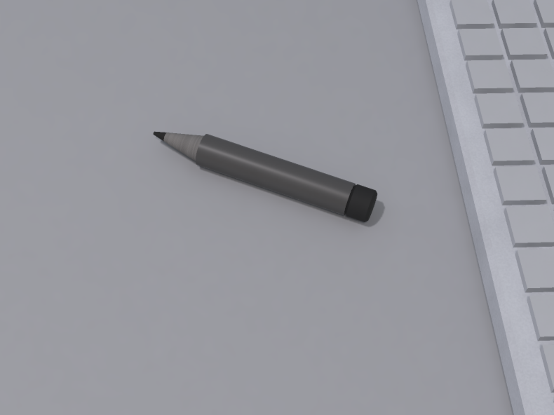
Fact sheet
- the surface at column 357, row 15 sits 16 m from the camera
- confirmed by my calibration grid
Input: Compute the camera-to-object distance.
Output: I think there's been a mix-up: it looks like 16.3in, not 16 m.
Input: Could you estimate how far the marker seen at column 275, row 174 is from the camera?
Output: 13.5in
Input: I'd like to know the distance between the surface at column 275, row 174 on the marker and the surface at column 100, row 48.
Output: 4.3in
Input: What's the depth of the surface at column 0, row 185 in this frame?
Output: 13.6in
